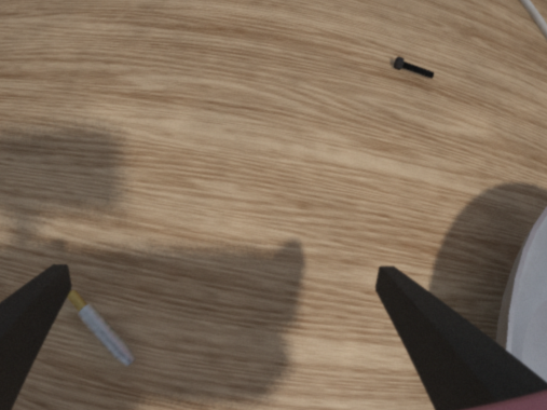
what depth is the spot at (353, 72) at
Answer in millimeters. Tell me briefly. That's 242mm.
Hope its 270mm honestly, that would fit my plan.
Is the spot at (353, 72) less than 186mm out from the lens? No.
